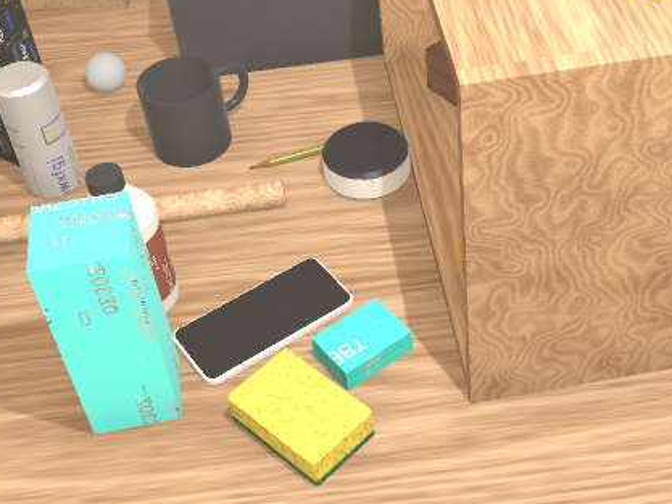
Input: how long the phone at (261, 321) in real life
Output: I'd put the phone at (261, 321) at 14.8 centimeters.
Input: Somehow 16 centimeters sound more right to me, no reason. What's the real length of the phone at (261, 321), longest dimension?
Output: close to 14.8 centimeters
